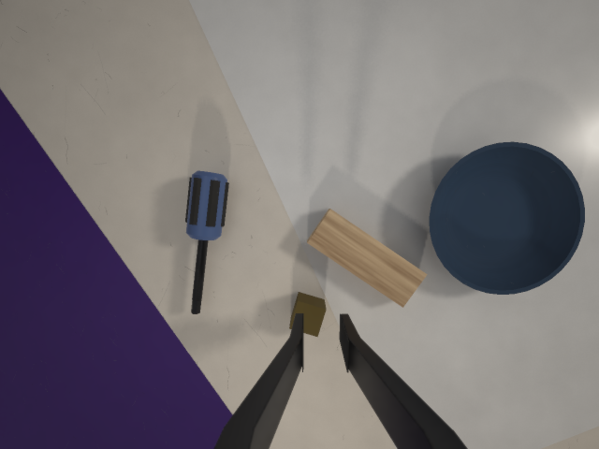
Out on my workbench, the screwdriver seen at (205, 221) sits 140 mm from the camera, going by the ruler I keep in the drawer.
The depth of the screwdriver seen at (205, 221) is 140 mm.
